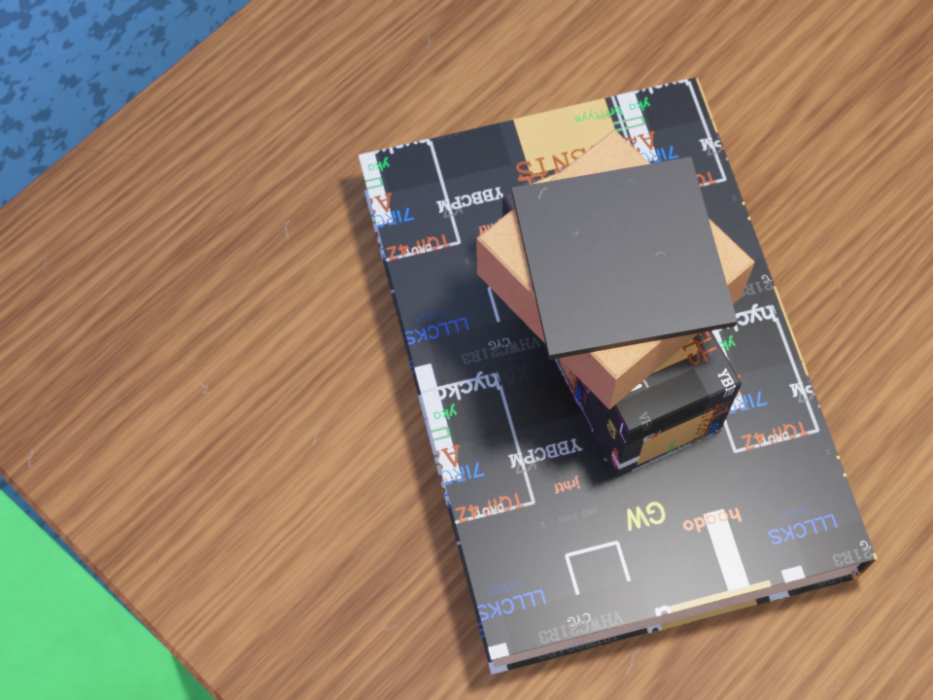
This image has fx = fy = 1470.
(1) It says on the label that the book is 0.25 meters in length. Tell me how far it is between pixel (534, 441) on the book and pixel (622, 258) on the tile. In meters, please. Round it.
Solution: I get 0.11 meters.
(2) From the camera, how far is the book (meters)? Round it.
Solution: The depth is 0.65 meters.
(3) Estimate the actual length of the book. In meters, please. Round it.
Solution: No need to estimate: it's 0.25 meters.
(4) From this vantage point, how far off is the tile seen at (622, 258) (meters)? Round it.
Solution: Depth: 0.57 meters.
